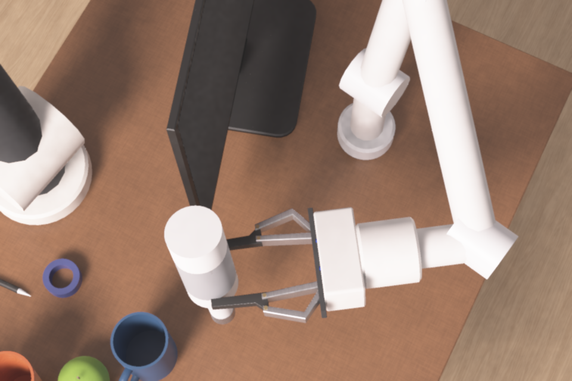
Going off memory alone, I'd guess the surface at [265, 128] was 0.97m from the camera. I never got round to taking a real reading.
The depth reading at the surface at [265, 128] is 1.43m.
